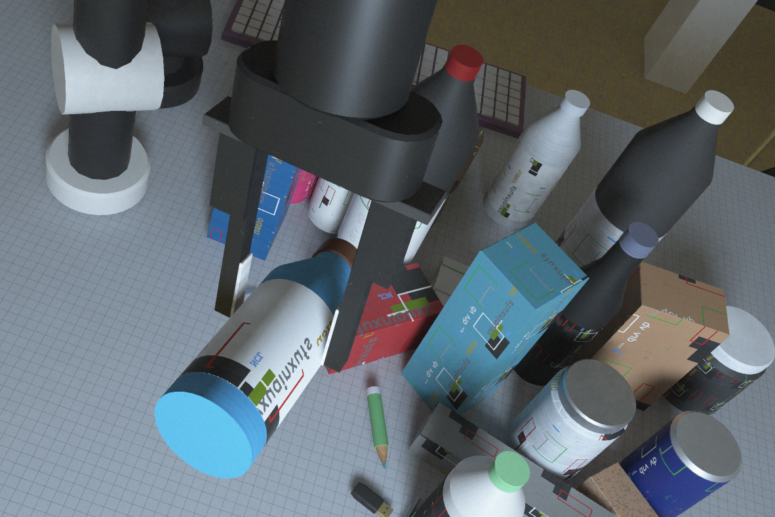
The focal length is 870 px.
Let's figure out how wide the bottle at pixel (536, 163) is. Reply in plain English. For the bottle at pixel (536, 163), the width is 6.6 cm.
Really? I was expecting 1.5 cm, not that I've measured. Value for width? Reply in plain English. Edge to edge, the bottle at pixel (536, 163) spans 6.6 cm.
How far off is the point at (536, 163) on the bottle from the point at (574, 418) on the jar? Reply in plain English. The point at (574, 418) on the jar and the point at (536, 163) on the bottle are 33.5 cm apart.
